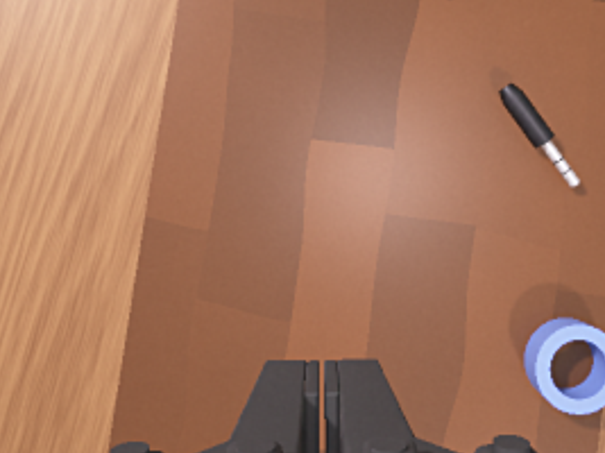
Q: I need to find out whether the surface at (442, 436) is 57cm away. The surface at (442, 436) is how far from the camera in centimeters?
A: 37.8
